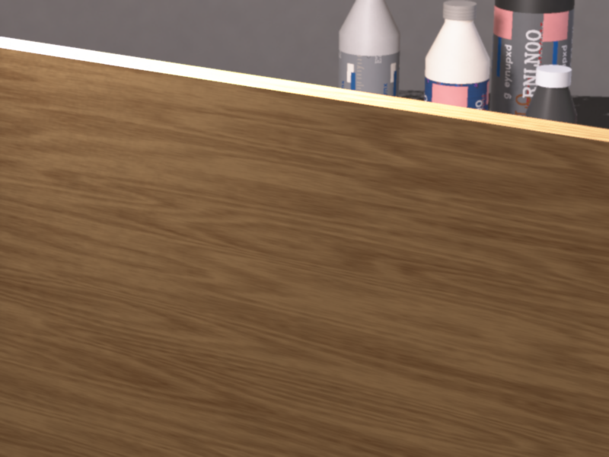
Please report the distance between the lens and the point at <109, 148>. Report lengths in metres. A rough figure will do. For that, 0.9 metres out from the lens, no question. 0.9 metres
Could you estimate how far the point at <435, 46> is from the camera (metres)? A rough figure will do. 1.51 metres
